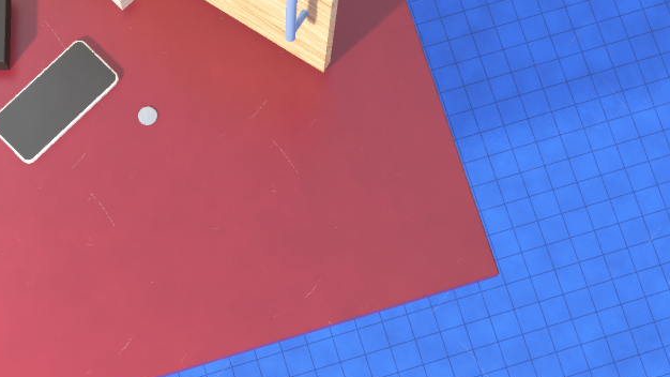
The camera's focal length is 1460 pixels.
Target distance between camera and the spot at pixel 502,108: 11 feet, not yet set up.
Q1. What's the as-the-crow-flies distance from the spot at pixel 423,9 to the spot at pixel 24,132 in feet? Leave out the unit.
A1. 4

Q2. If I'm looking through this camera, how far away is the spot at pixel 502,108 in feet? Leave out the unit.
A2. 8

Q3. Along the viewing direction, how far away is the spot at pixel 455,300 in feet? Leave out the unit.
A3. 8

